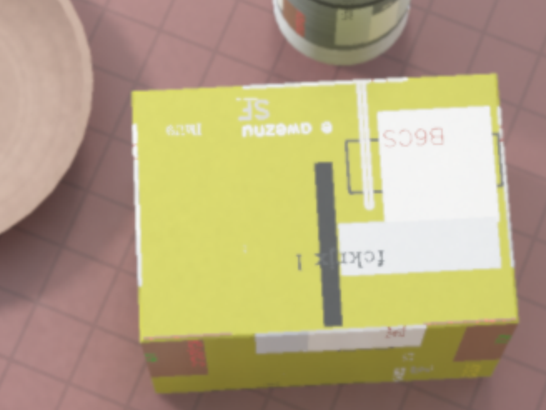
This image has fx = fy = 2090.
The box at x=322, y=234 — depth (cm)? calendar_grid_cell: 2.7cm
around 62.9 centimeters
